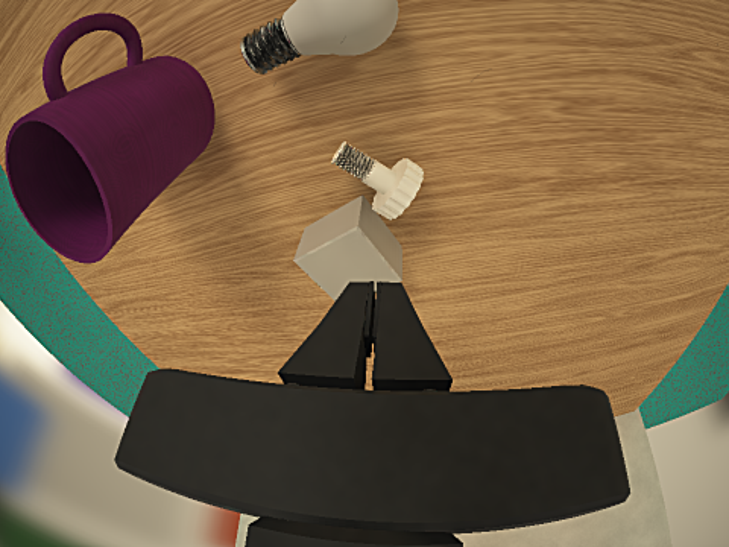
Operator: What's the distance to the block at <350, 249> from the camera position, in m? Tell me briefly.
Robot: Estimated at 0.211 m.
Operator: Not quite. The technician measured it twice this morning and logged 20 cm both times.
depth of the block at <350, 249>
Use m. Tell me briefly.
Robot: According to the information above, 0.2 m.
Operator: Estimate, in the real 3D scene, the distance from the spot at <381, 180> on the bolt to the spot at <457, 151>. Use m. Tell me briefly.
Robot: It comes to 0.053 m.
